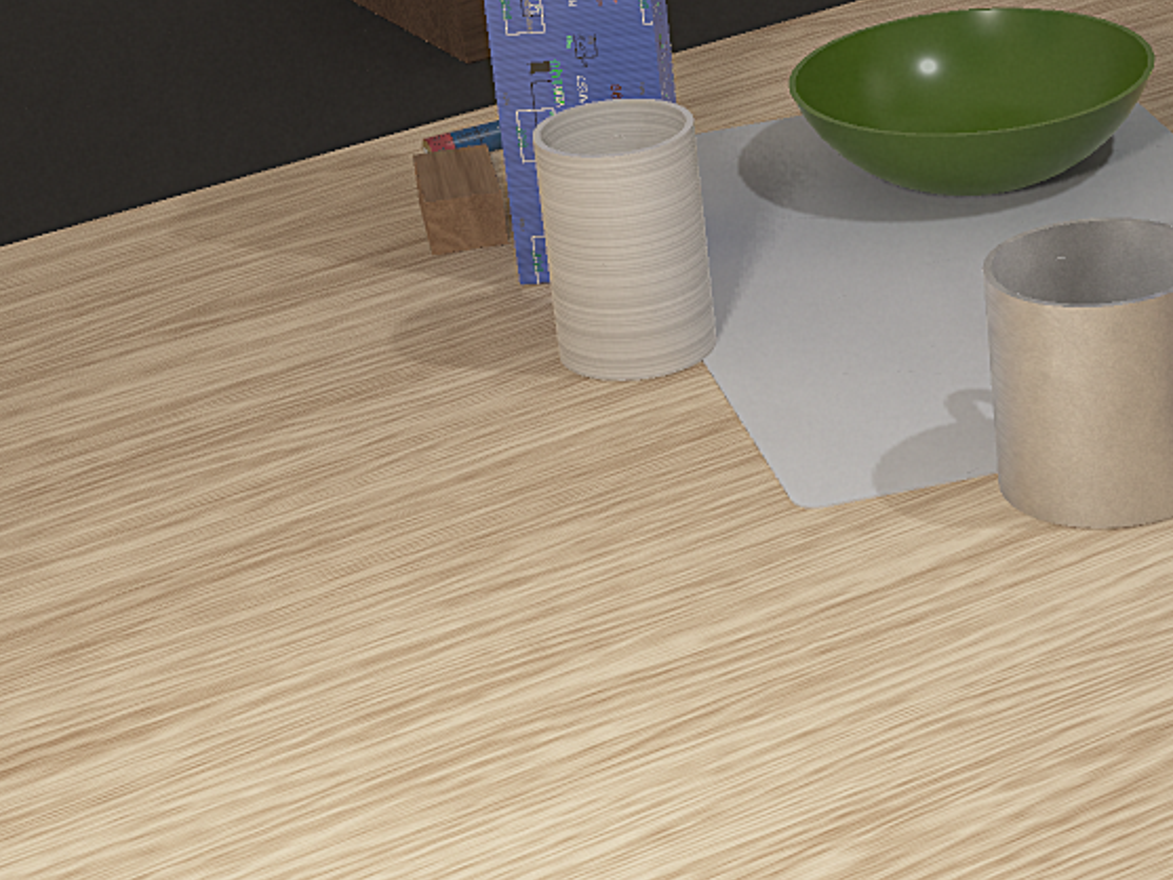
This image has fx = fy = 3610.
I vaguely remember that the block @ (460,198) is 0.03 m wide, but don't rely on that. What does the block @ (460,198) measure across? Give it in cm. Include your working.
Depth ≈ 163.0 cm
Edges: (419, 205), (501, 193)
Apparent size = √((501 − 419)² + (205 − 193)²) = 83 px
Actual size = depth × apparent size ÷ focal length = 163.0 × 83 ÷ 3610 = 3.7 cm
